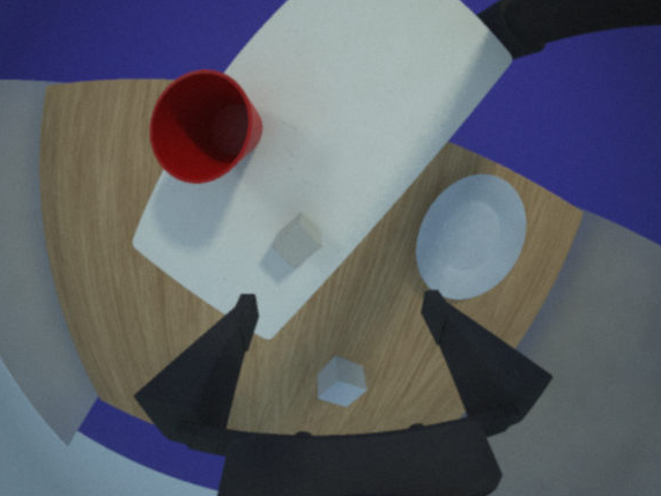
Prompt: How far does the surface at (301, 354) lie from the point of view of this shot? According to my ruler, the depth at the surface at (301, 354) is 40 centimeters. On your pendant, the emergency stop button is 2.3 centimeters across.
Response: 40 centimeters

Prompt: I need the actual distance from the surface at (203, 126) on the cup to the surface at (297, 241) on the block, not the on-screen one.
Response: around 16.4 centimeters

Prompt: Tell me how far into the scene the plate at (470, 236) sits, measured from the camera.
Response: around 32.9 centimeters

